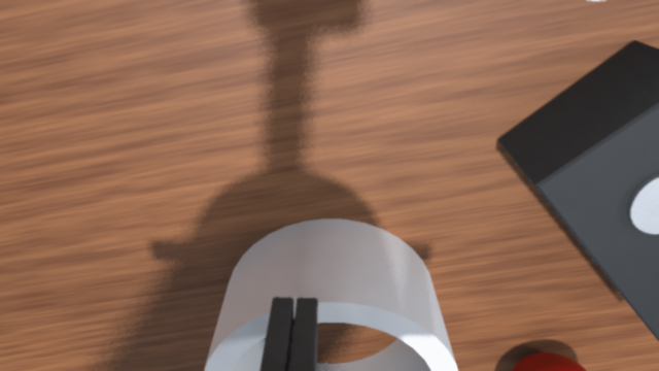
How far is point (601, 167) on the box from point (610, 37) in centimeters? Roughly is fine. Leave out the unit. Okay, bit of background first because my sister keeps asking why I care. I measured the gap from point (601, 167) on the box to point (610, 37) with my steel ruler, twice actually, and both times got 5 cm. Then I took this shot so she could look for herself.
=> 5
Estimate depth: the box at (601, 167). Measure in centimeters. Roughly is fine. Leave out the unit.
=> 14
